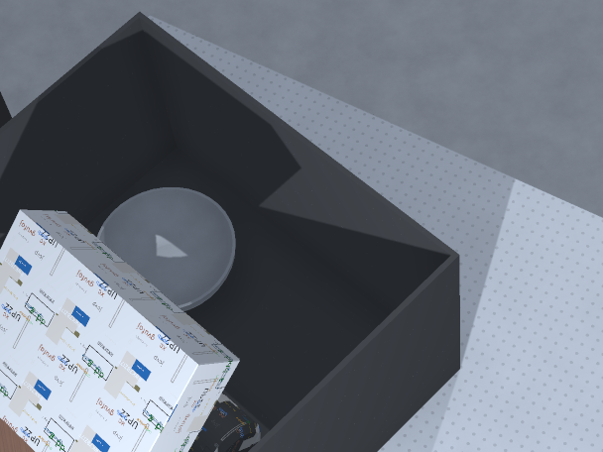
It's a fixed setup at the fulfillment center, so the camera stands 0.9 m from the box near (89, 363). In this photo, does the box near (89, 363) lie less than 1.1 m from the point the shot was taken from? Yes
